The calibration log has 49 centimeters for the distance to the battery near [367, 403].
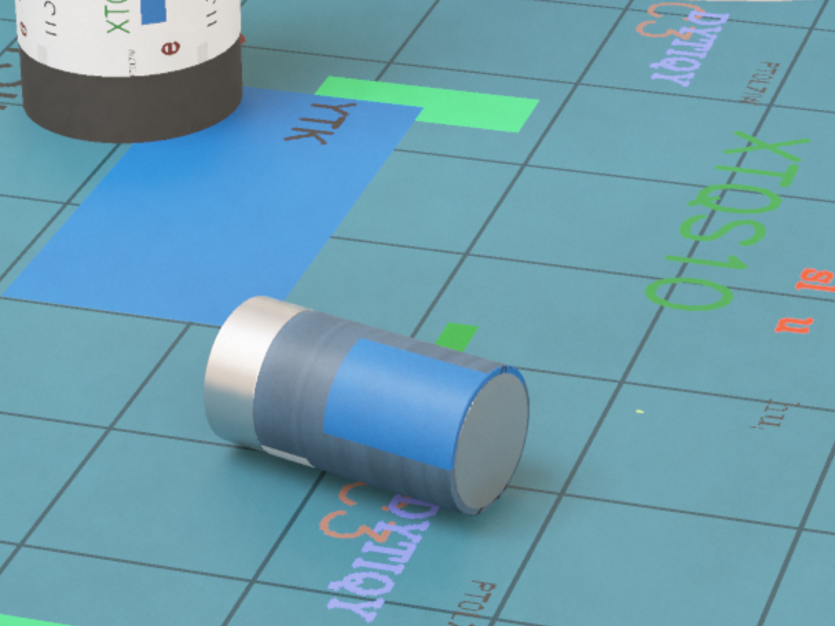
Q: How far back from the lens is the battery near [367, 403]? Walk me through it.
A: Depth ≈ 49.0 cm (from the question)
So the depth is 49.0 cm.
